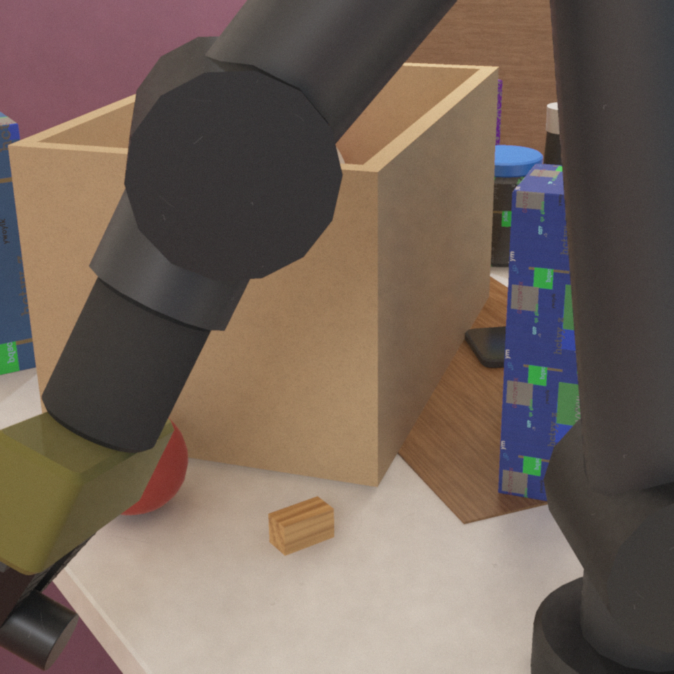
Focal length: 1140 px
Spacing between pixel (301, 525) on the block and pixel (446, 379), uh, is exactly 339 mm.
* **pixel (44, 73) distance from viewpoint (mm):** 1689
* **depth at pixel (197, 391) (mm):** 1012
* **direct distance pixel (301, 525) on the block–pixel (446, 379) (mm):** 339
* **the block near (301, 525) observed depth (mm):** 898
